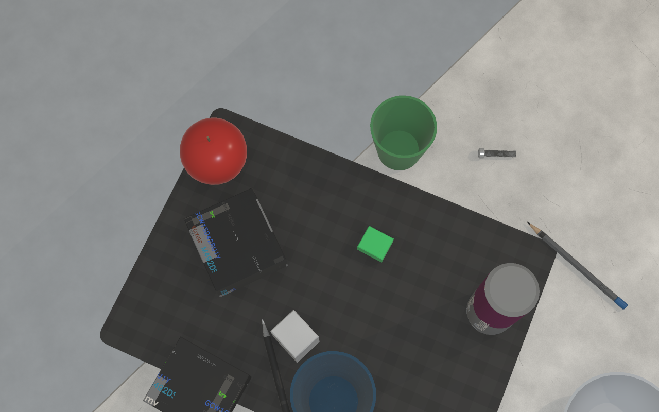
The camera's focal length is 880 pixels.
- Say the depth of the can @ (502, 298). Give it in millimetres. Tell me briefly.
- Roughly 843 millimetres.
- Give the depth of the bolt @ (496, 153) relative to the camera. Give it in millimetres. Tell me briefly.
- 1019 millimetres.
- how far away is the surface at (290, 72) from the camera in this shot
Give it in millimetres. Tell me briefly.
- Approximately 1919 millimetres.
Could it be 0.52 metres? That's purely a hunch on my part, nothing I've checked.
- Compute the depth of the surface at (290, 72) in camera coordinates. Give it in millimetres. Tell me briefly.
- 1919 millimetres from the camera.
